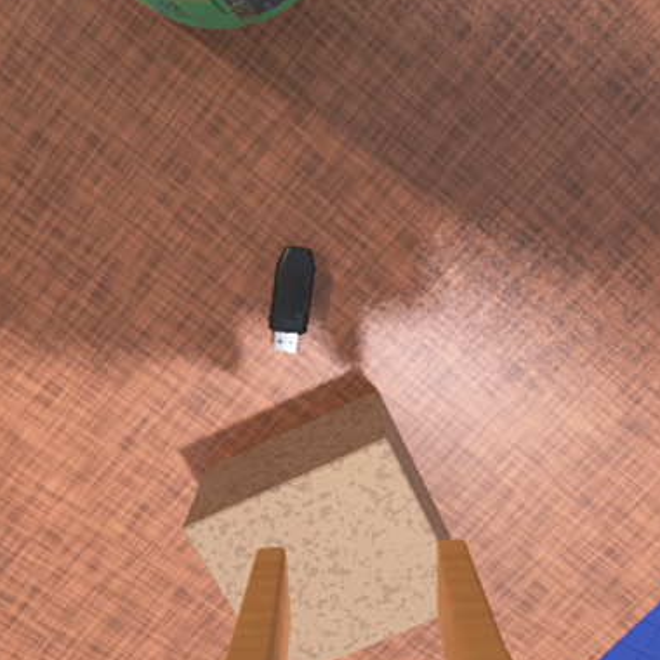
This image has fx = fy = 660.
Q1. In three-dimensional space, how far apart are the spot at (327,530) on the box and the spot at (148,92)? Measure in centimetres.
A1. Taking depth into account, the spot at (327,530) on the box and the spot at (148,92) are 14.2 centimeters apart.

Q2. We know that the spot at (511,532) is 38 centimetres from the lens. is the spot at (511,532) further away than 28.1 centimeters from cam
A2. Yes.

